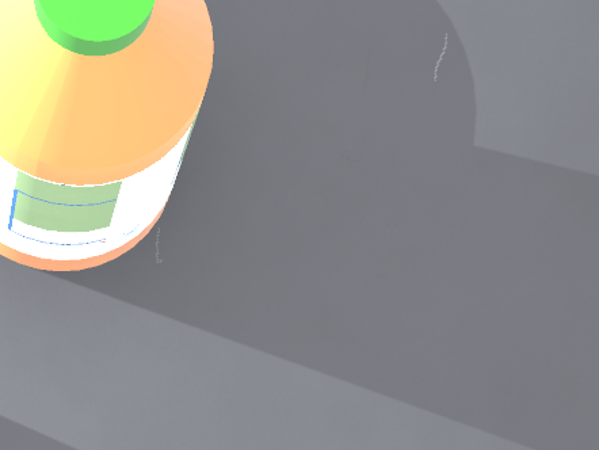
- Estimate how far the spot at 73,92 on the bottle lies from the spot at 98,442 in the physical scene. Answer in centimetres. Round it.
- around 16 cm
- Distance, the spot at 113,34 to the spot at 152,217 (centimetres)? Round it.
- around 15 cm
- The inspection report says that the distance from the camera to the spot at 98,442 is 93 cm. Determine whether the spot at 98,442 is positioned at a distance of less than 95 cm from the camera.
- yep
